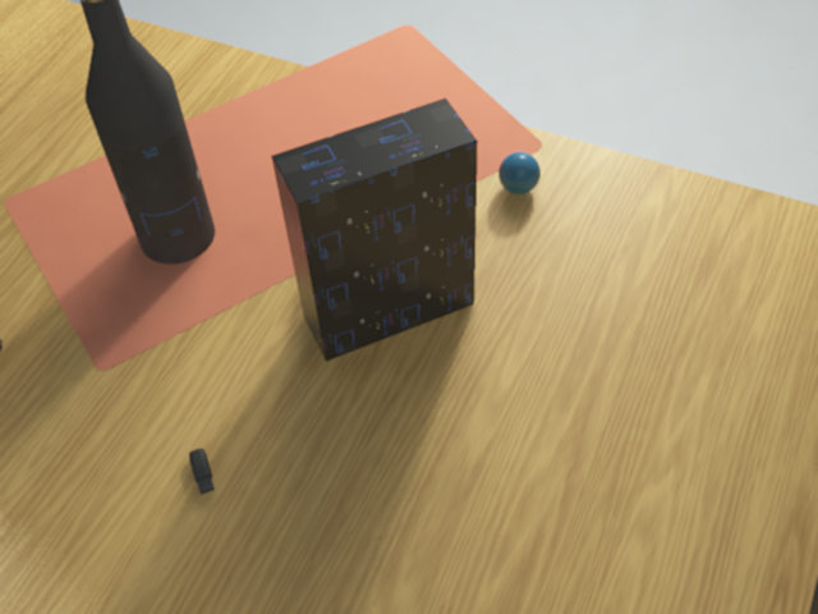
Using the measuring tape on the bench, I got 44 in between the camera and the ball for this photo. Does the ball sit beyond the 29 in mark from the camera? yep
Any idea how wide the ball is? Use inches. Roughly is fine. 2
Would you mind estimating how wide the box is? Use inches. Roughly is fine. 7
